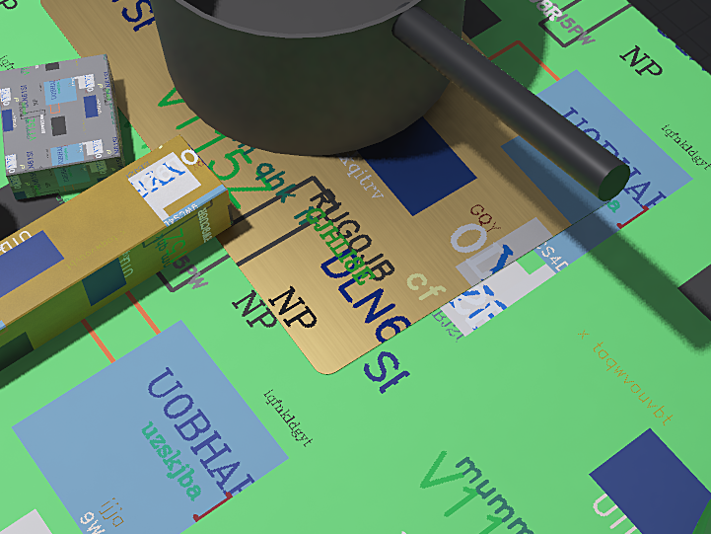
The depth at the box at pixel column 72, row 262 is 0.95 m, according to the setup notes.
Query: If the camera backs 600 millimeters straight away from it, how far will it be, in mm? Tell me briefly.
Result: It works out to 1550 millimeters.
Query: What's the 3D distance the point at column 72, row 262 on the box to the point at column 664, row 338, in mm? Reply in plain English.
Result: Straight-line distance, the point at column 72, row 262 on the box to the point at column 664, row 338: 403 millimeters.
